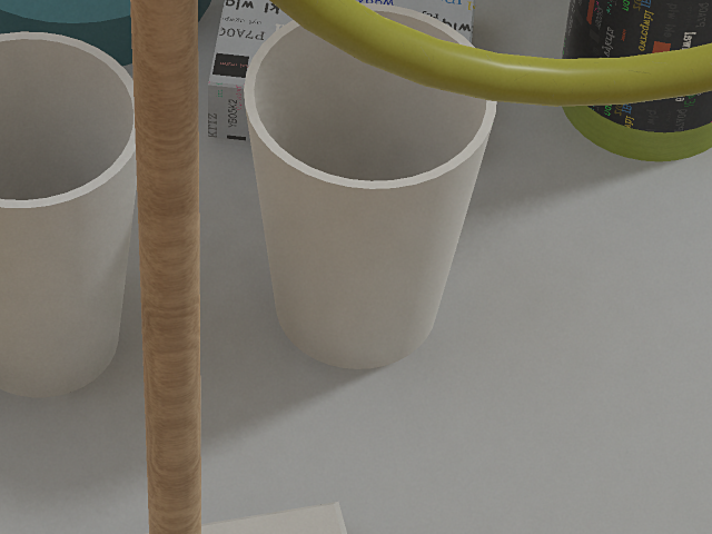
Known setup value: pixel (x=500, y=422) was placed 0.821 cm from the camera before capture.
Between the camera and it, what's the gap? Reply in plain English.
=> About 0.821 meters, going by the photo. Is 0.821 cm a typo?
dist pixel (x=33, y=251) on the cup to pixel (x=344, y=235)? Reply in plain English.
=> ~0.091 meters
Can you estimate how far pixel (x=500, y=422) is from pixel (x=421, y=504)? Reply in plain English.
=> ~0.041 meters
